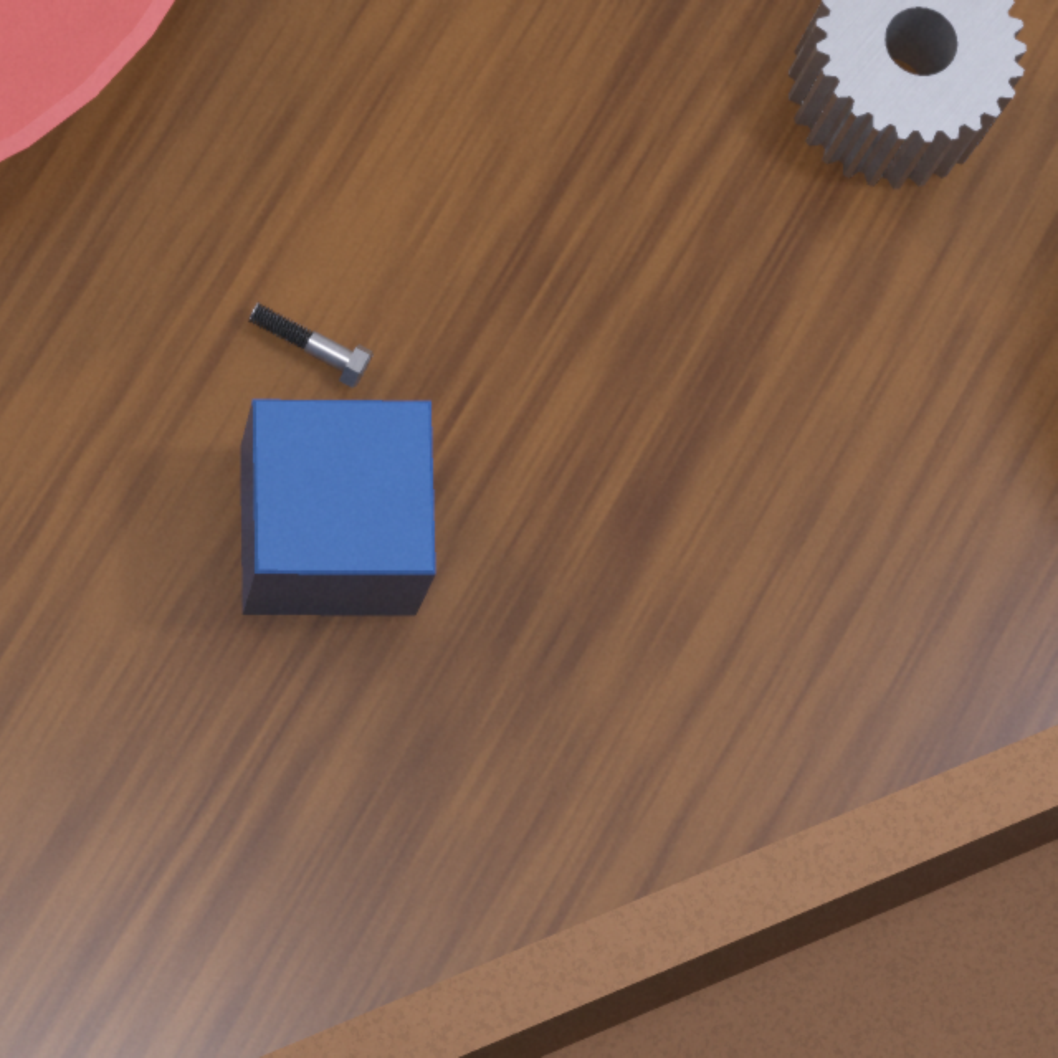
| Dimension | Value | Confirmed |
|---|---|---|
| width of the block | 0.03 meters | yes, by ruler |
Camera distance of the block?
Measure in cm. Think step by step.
True size = 3.0 cm (given)
Edge pixels: (242, 507), (433, 507)
Size in the image = 433 - 242 = 191 px
Focal length ~ 3980 px
Depth = focal length * true size / size in the image = 3980 * 3.0 / 191 = 62.5 cm
